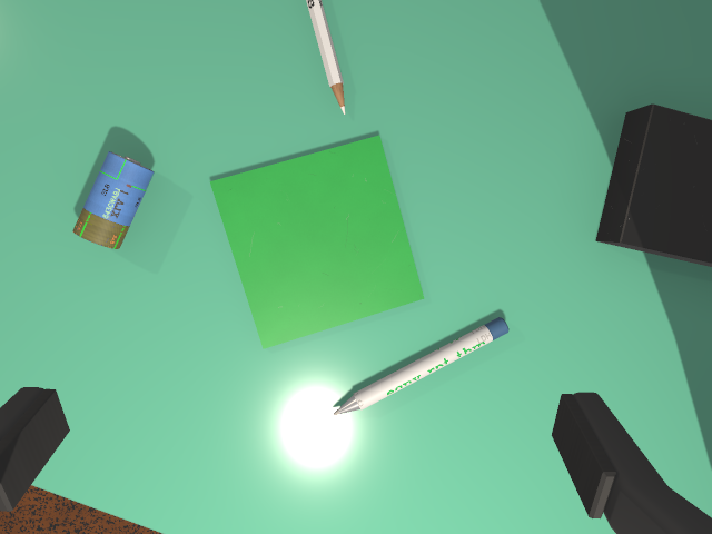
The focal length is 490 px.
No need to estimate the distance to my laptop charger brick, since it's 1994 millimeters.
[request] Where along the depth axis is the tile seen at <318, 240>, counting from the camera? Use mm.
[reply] The z-distance from the camera to the tile seen at <318, 240> is 309 millimeters.
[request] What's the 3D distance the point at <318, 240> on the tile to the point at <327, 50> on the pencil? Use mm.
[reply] Between the point at <318, 240> on the tile and the point at <327, 50> on the pencil, the distance is 115 millimeters.
